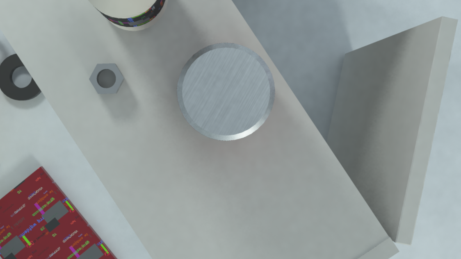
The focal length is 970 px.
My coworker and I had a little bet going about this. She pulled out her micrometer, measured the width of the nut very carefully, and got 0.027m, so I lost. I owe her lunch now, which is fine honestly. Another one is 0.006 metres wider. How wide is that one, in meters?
0.033
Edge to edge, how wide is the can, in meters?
0.074
